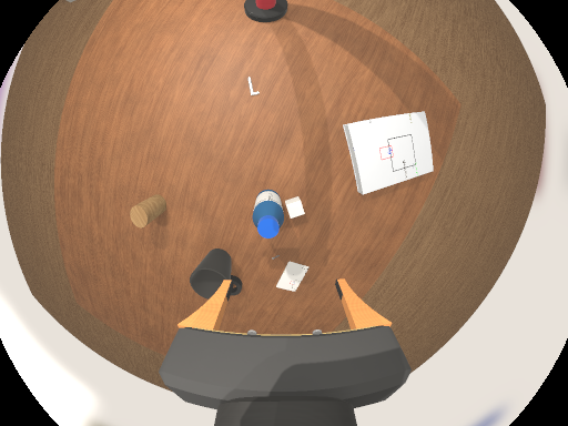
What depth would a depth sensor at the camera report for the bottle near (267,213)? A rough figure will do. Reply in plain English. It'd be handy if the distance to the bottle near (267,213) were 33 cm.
The distance between the lens and the bottle near (267,213) is 28 cm.
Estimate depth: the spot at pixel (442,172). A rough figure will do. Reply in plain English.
The distance from the camera to the spot at pixel (442,172) is 105 cm.
